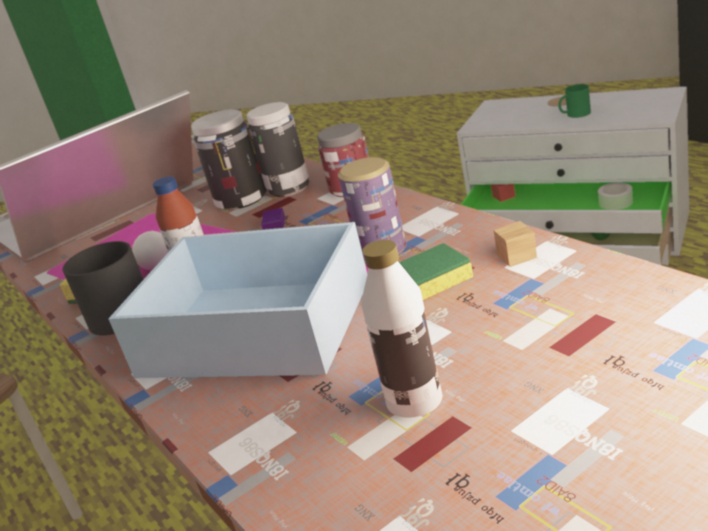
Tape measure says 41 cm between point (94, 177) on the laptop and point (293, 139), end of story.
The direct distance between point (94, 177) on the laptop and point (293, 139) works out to 41 cm.
